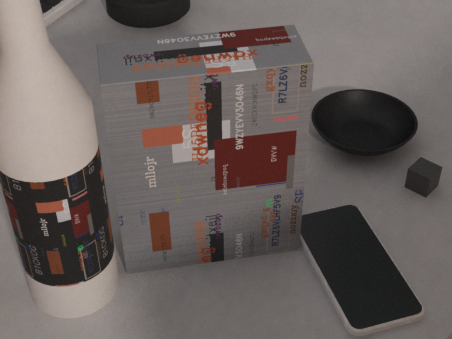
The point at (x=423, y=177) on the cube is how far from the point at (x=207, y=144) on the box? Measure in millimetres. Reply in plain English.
Roughly 249 mm in a straight line.
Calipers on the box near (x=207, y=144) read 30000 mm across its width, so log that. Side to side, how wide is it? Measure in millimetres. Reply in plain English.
About 155 mm, going by the photo. Is 30000 mm a typo?
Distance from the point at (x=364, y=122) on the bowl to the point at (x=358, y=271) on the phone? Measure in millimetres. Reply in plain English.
Around 226 mm.
